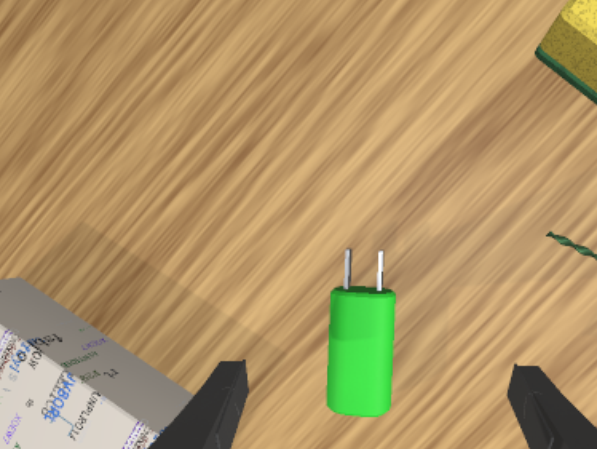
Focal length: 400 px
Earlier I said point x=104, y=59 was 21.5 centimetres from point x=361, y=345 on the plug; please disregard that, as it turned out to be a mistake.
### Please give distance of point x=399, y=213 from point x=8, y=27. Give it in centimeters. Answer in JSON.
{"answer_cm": 19.8}

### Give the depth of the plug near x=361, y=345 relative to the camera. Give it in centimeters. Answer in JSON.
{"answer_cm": 14.3}

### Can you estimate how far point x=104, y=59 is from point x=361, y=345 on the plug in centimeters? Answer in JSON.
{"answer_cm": 16.7}

